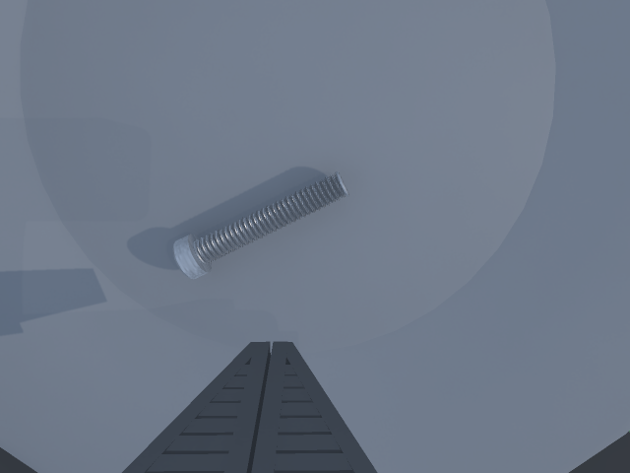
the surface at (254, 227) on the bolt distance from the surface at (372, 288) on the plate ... 4.1 centimeters
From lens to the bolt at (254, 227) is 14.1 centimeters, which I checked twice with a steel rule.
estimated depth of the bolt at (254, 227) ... 14.1 centimeters
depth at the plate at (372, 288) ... 15.2 centimeters
